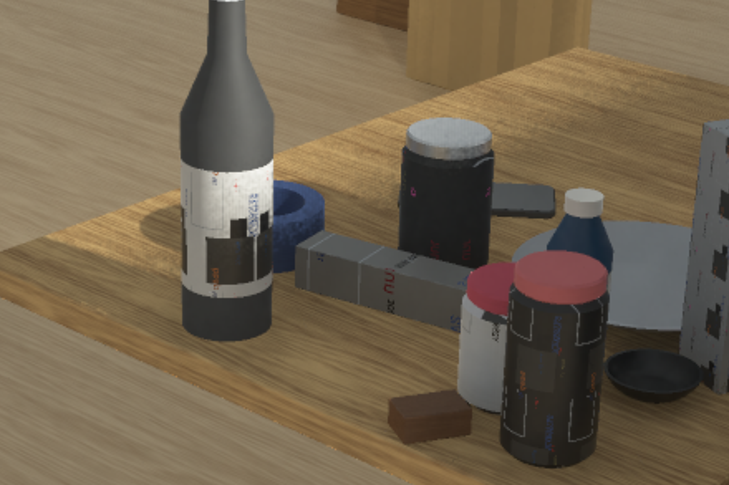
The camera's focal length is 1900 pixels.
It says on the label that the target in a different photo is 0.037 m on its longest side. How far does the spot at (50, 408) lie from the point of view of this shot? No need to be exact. The camera is 3 m from the spot at (50, 408).
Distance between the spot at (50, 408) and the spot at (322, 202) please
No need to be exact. My estimate is 1.4 m.
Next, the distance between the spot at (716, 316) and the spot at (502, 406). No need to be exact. Looks like 0.2 m.
